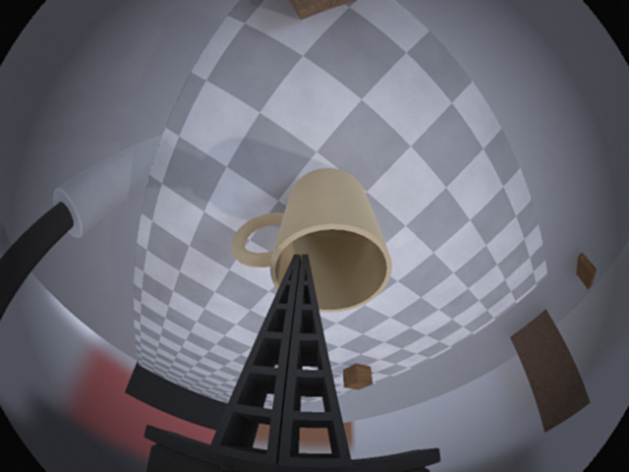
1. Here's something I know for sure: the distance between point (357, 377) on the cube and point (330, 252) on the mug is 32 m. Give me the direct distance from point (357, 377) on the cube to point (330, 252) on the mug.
Roughly 32 cm. The 32 m figure must have the wrong number or unit.
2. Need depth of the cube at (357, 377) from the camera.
around 36.7 cm
